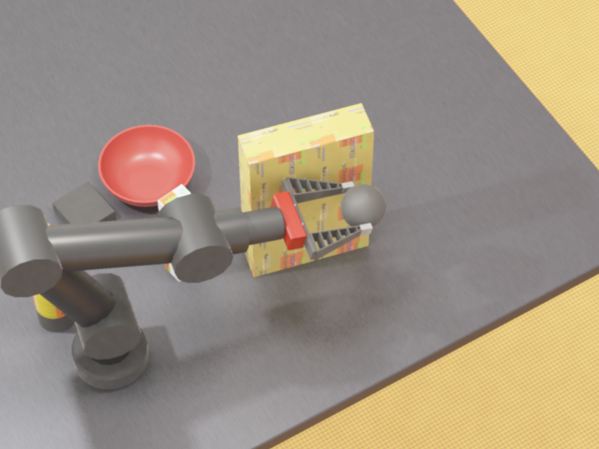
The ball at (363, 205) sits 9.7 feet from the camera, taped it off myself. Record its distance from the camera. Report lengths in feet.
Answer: 9.7 feet
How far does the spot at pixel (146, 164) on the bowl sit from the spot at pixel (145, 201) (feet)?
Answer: 0.4 feet
